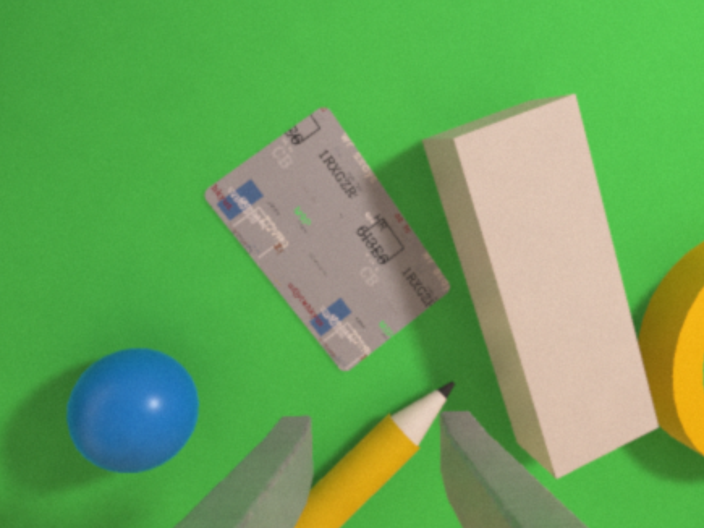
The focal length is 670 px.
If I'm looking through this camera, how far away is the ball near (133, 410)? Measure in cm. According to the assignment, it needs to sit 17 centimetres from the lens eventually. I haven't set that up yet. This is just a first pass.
Along the camera's viewing axis, the ball near (133, 410) is 20.5 cm out.
